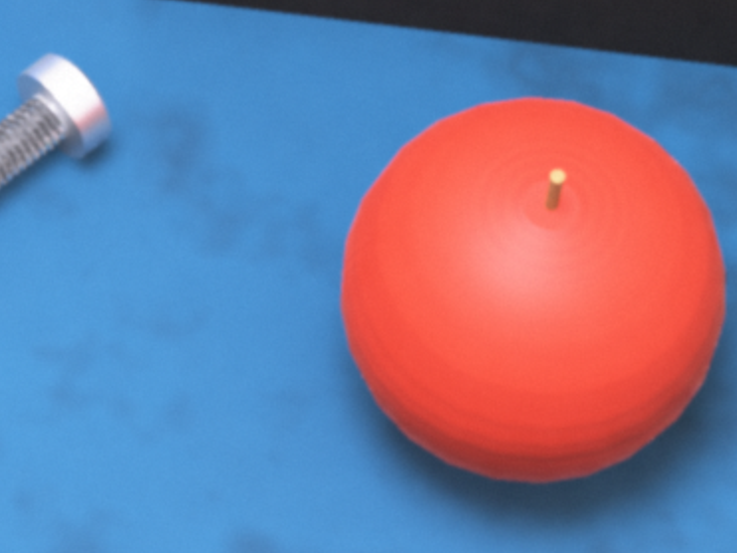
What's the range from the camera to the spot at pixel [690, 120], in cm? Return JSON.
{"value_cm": 80}
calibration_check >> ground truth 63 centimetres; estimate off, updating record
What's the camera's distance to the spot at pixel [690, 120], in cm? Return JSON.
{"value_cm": 63}
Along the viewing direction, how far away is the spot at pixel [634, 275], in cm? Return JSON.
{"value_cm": 56.5}
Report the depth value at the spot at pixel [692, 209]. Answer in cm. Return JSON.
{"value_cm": 57.6}
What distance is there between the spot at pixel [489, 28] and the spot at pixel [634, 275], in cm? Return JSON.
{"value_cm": 7.8}
